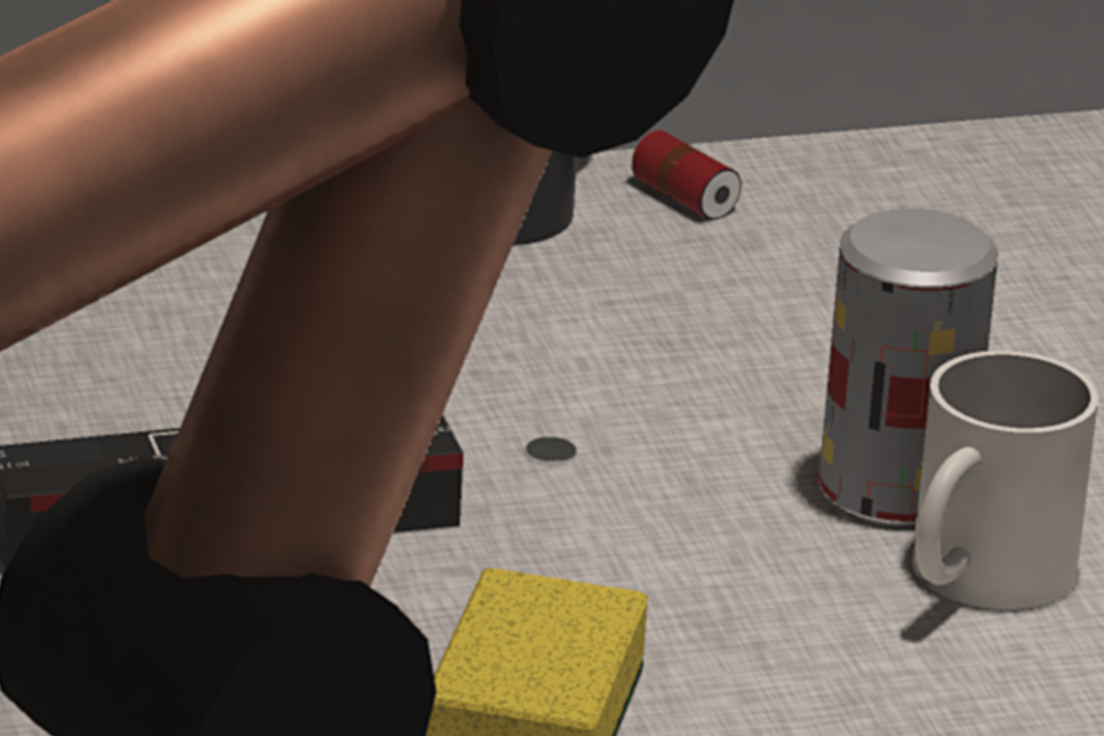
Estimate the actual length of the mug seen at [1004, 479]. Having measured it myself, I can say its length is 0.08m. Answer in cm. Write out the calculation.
True size = 8.0 cm (given)
No estimate is needed, so the answer is 8.0 cm.
